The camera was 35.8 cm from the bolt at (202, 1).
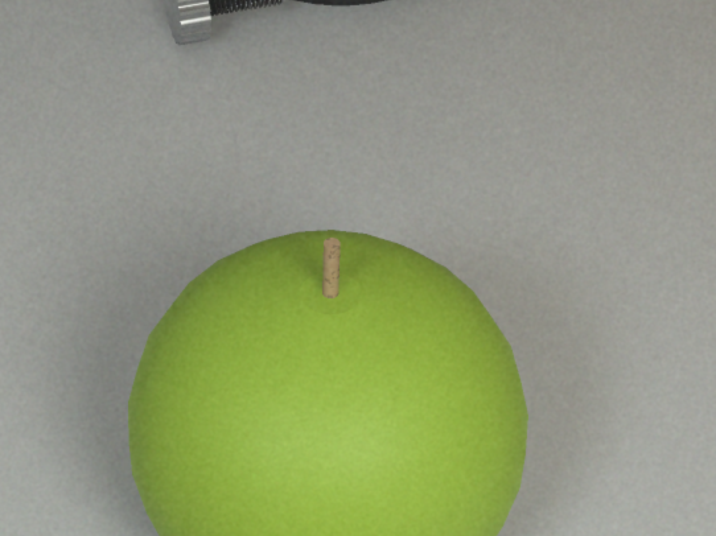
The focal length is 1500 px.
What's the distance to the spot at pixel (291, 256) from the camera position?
About 22.8 cm.

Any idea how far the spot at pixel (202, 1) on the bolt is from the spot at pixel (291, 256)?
About 14.6 cm.

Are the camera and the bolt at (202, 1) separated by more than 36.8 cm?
No.

